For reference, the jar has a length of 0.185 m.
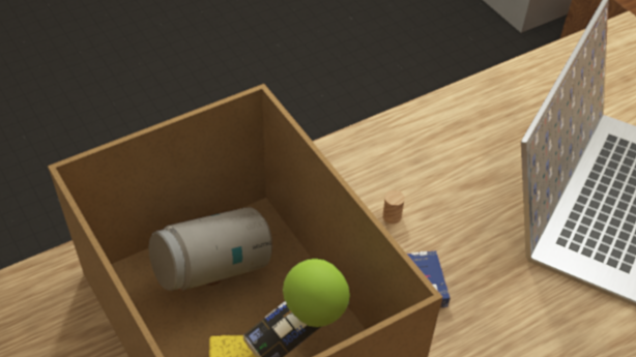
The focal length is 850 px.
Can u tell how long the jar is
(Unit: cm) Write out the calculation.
Actual size = 18.5 cm (from the question)
So the length is 18.5 cm.
